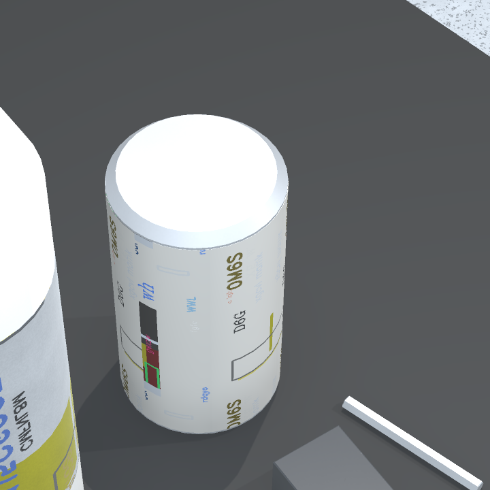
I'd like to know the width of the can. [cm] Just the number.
6.4
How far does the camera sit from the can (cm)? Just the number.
57.1
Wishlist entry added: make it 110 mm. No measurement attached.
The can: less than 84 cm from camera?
Yes.
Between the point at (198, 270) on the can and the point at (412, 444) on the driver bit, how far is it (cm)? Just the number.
13.1
